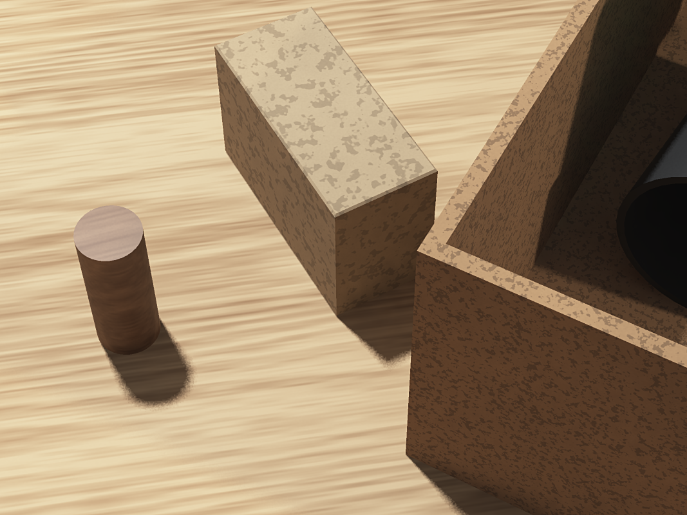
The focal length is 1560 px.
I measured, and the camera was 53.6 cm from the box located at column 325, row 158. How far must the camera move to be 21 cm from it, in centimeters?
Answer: 32.6 cm.
